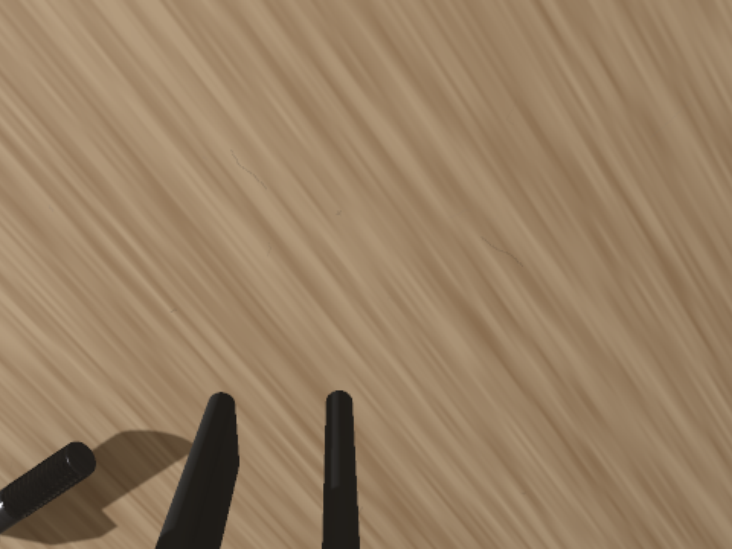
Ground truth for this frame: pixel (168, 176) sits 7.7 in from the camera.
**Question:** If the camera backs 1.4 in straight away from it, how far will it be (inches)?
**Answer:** 9.1 in.

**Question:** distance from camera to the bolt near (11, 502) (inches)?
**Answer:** 8.4 in.

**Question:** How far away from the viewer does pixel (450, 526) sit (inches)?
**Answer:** 9.5 in.

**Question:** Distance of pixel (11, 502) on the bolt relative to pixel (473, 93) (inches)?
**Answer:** 8 in.

